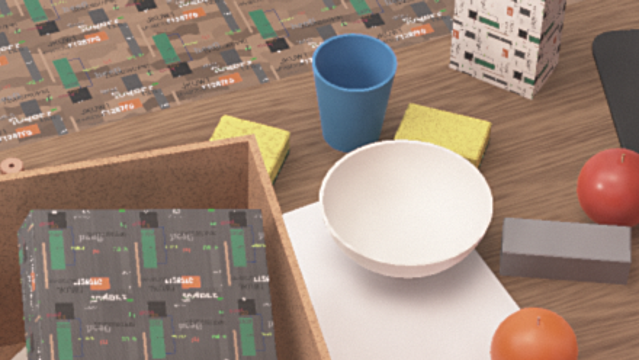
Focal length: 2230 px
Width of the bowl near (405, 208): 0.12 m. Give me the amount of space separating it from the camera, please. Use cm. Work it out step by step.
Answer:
True size = 12.0 cm (from the question)
Edge pixels: (321, 208), (491, 208)
Size in the image = 491 - 321 = 170 px
Depth = focal length * true size / size in the image = 2230 * 12.0 / 170 = 157.4 cm
